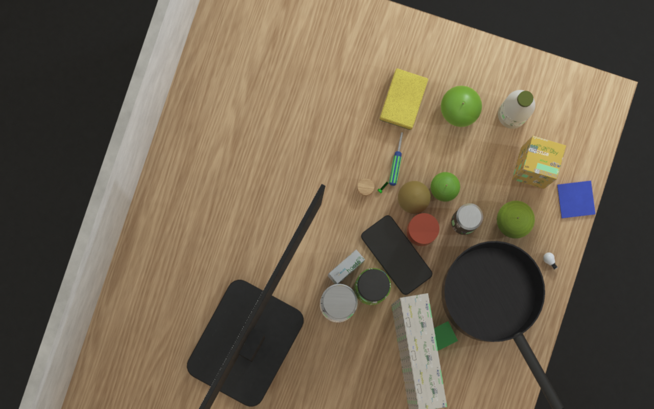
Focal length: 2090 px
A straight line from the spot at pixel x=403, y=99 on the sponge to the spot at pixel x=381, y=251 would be 0.31 m long.
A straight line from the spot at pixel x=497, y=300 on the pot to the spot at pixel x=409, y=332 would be 0.37 m long.
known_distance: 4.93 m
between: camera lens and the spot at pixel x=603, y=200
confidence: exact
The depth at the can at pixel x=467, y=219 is 3.97 m.
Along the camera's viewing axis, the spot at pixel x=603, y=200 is 4.93 m out.
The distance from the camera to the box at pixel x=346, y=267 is 4.01 m.
